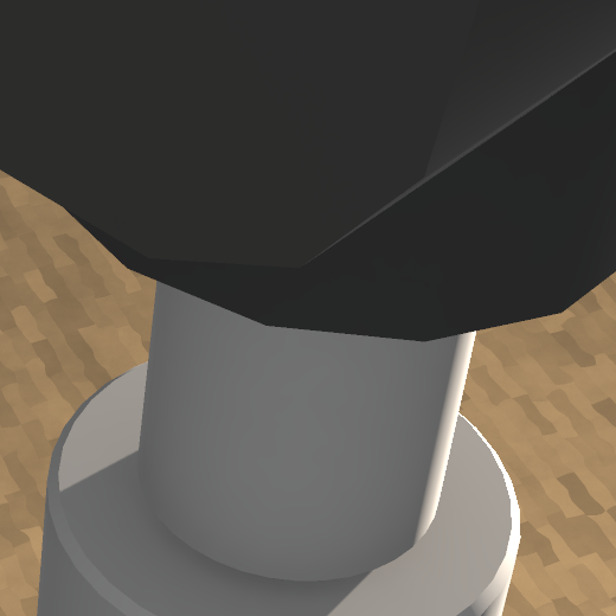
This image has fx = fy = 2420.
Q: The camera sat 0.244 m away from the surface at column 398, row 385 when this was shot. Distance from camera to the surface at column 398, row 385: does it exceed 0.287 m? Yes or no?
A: no
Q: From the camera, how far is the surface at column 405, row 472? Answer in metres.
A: 0.254
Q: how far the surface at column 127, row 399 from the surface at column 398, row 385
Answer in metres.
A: 0.048
